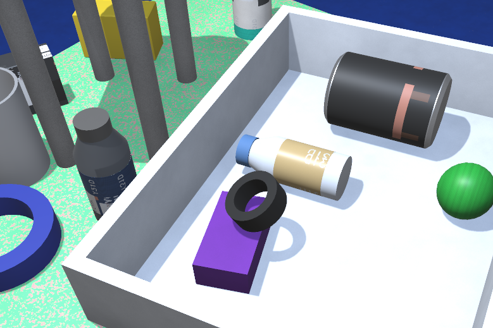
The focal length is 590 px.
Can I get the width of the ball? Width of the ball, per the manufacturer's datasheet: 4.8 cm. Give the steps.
True size ~ 4.8 cm (from the question)
Answer: 4.8 cm
